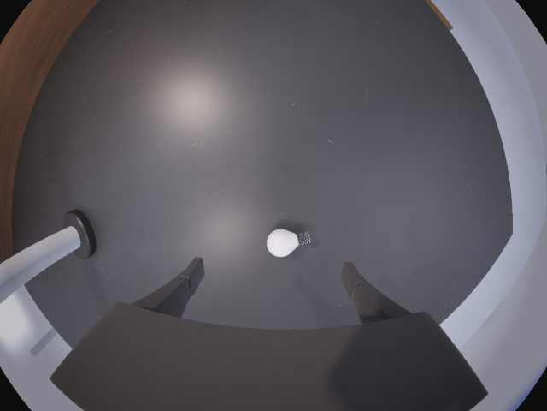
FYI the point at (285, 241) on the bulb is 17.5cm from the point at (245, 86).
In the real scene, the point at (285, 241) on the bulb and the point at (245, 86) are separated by 17.5cm, point to point.
